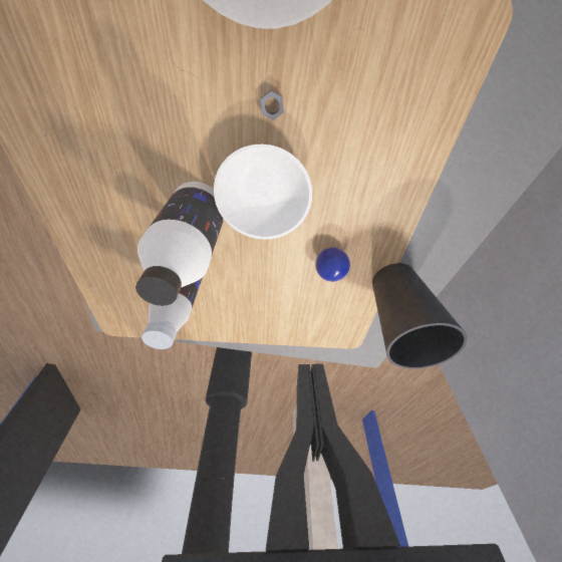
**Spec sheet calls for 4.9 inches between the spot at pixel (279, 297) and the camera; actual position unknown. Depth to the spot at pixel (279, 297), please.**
16 inches.

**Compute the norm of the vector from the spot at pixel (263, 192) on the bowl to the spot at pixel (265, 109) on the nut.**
3.1 inches.

